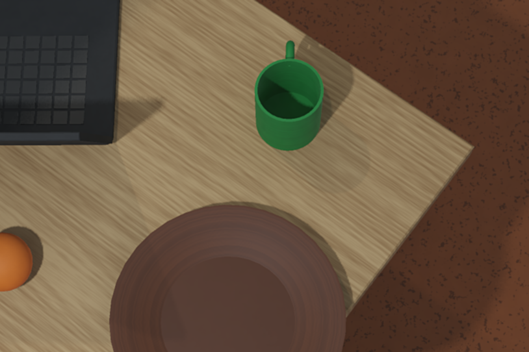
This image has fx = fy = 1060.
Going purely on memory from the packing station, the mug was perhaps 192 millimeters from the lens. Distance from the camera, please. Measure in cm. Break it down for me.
True span ≈ 7.4 cm
Opposite edges: (255, 95), (322, 95)
Span in the image = 322 − 255 = 67 px
Depth = focal length × true span / span in the image = 1060 × 7.4 / 67 = 117.1 cm
